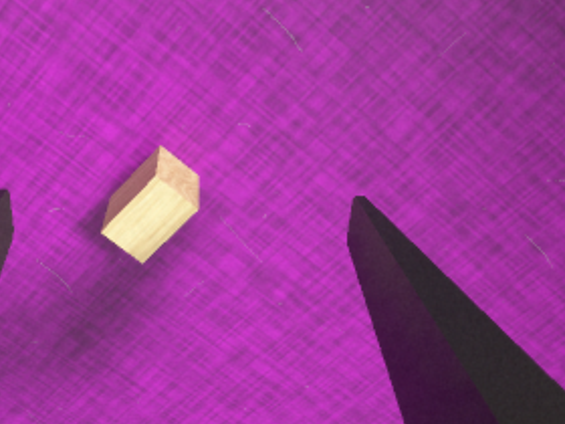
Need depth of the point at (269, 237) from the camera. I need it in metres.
0.297
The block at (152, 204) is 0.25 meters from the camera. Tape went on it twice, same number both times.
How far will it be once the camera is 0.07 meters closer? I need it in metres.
0.18
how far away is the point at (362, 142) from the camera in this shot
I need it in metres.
0.28
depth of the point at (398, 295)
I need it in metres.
0.159
